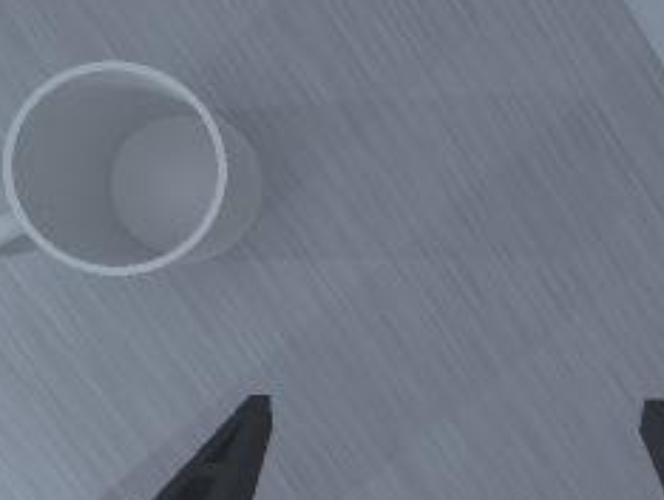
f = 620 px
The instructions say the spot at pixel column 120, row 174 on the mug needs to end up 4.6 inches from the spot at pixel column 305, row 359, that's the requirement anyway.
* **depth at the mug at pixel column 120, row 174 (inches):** 12.8
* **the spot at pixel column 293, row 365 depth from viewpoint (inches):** 13
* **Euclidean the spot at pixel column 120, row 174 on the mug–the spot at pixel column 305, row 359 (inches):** 5.1
